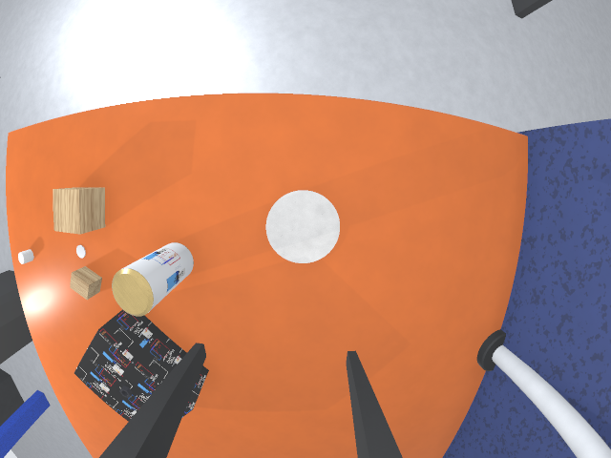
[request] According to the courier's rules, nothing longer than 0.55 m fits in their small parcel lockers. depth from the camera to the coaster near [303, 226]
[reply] 0.362 m
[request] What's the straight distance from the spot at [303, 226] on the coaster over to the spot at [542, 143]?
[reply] 0.425 m
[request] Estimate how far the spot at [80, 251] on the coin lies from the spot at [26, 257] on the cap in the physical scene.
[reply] 0.159 m
